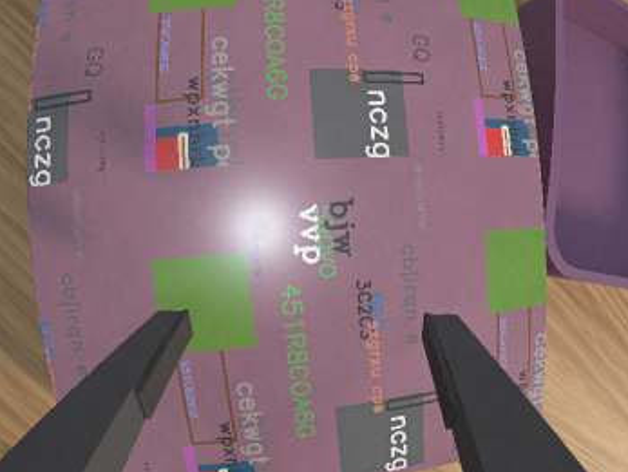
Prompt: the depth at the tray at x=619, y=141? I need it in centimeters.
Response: 22 centimetres

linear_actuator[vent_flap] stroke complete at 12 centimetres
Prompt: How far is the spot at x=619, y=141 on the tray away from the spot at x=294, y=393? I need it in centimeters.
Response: 25 centimetres

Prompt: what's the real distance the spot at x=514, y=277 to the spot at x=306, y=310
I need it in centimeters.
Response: 8 centimetres

